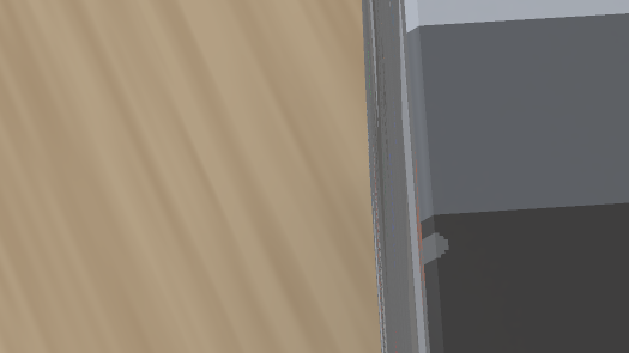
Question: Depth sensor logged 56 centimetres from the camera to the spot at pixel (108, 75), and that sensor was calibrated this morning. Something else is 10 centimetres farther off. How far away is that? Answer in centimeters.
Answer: 66 centimetres

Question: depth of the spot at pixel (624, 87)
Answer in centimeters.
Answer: roughly 21 centimetres

